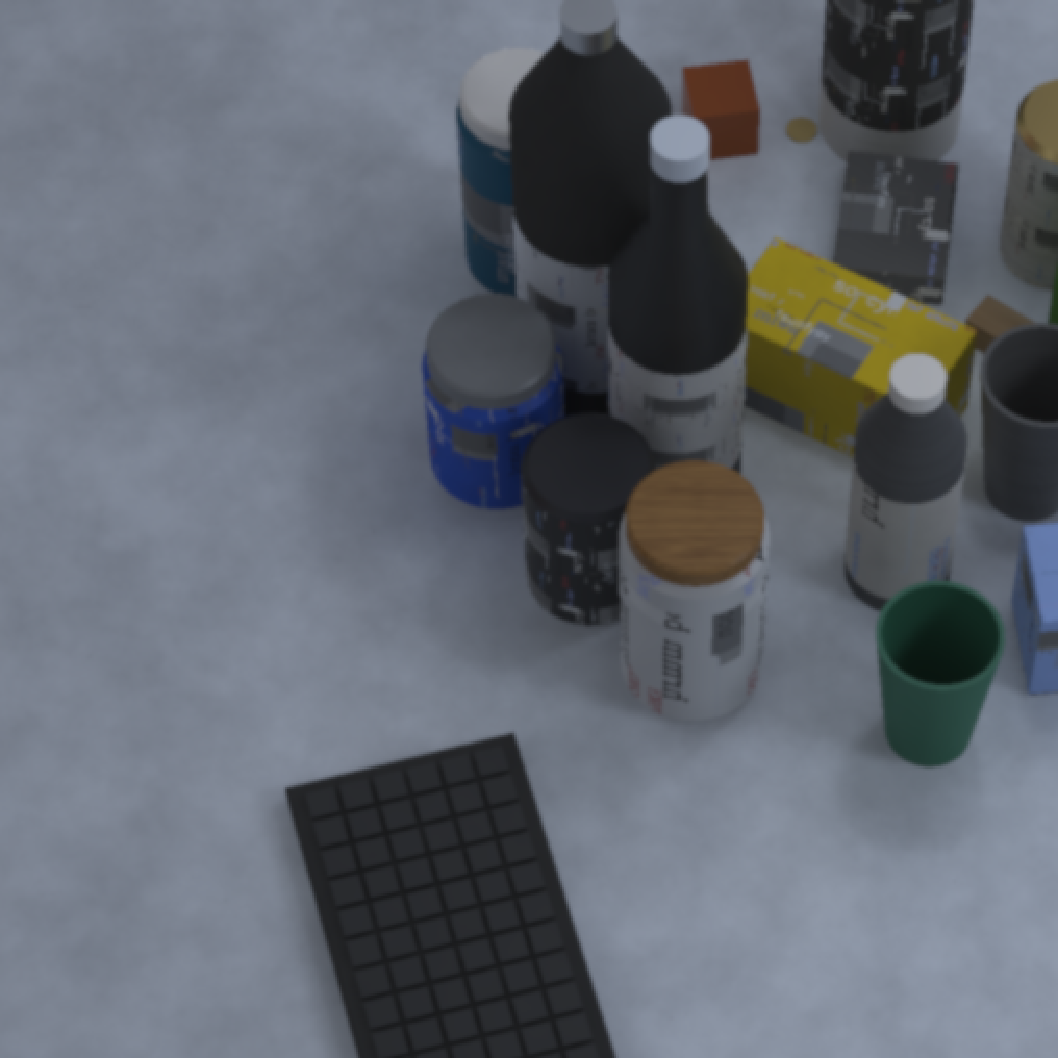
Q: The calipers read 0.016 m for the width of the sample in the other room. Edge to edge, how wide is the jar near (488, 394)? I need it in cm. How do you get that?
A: Depth ≈ 202.2 cm
Opposite edges: (425, 400), (563, 400)
Apparent span = 563 - 425 = 138 px
Focal length ≈ 3620 px
Real span = depth × apparent span / focal length = 202.2 × 138 / 3620 = 7.7 cm
